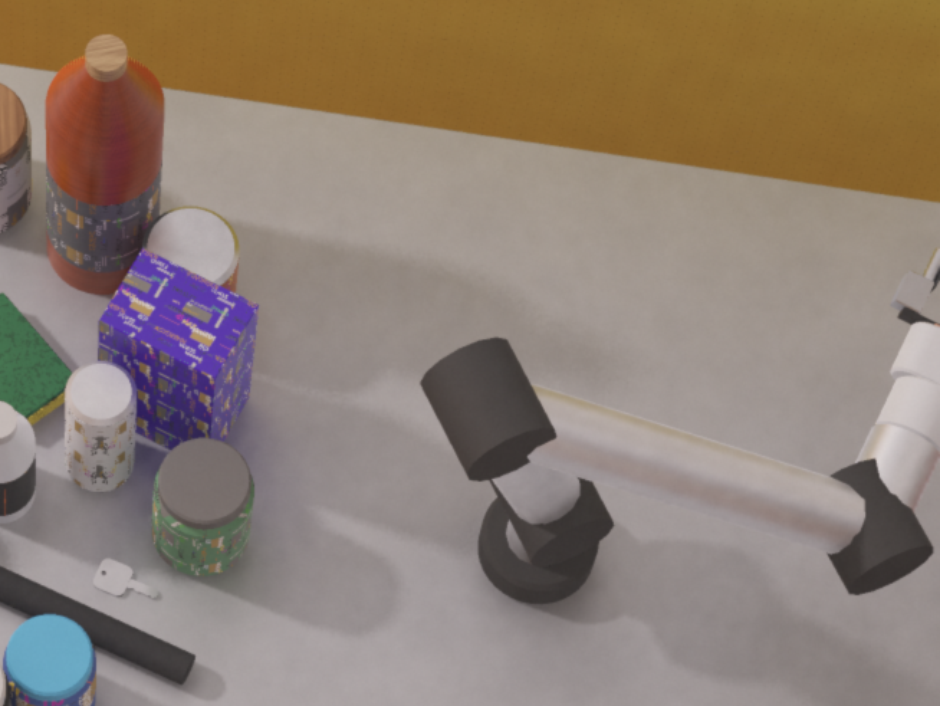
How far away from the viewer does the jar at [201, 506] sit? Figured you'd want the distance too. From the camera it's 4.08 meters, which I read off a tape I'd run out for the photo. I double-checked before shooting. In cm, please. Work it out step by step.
Depth ≈ 408.0 cm (given)
There's nothing to calculate: the depth is 408.0 cm.
